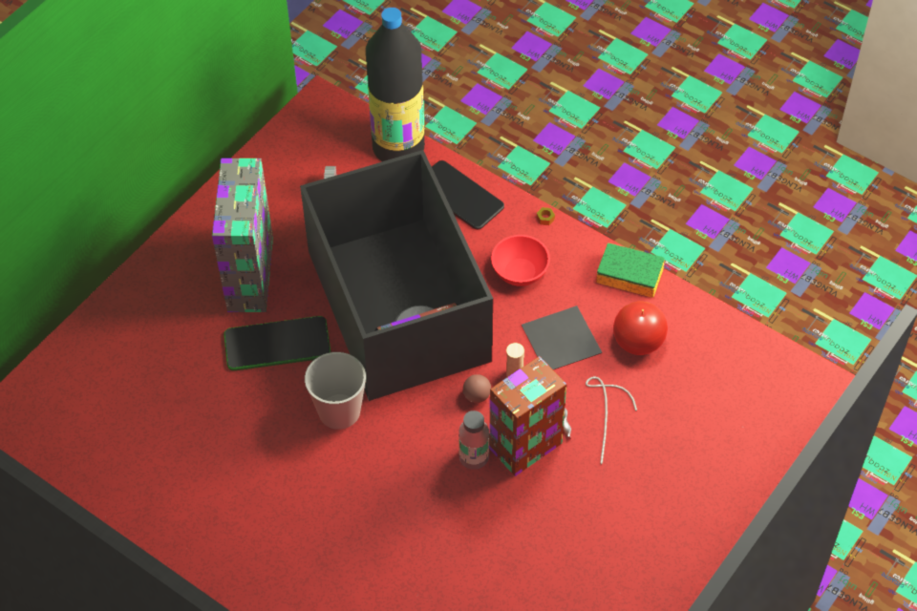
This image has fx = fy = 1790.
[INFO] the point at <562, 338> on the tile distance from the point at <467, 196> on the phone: 0.31 m
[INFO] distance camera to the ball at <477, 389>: 2.67 m
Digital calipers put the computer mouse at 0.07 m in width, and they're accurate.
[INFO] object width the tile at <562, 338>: 0.09 m
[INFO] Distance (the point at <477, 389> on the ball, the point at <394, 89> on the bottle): 0.5 m
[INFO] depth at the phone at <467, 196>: 2.92 m
